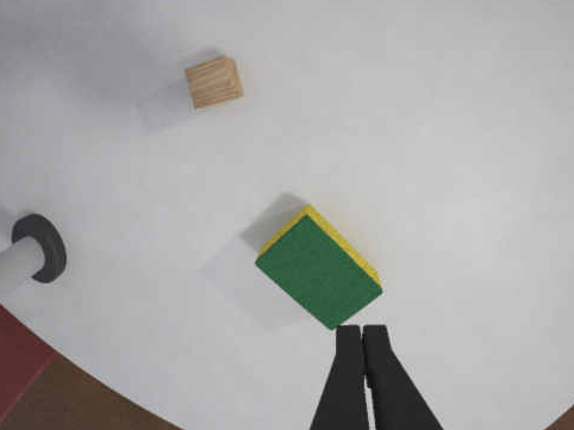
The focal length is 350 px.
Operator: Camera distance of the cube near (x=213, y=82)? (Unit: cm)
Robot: 27 cm
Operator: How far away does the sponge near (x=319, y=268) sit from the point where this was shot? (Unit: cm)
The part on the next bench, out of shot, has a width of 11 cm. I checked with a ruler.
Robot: 30 cm
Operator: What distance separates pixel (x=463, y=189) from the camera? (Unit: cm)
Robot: 30 cm
